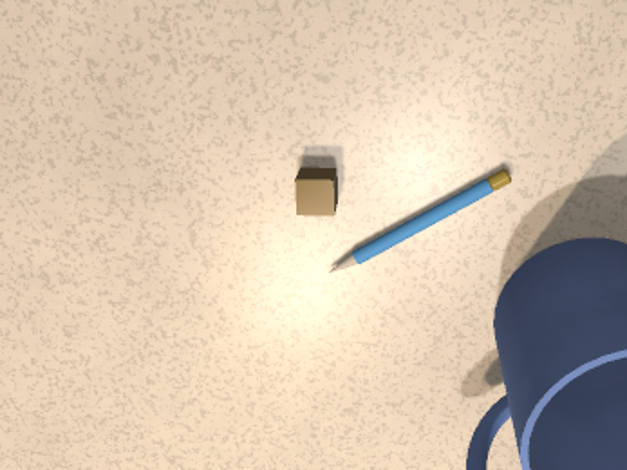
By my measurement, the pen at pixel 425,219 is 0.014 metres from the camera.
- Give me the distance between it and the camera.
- Roughly 0.32 metres. The 0.014 metres figure must have the wrong number or unit.
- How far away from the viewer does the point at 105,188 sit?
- 0.34 metres from the camera.
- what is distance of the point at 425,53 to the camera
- It's roughly 0.29 metres from the lens.
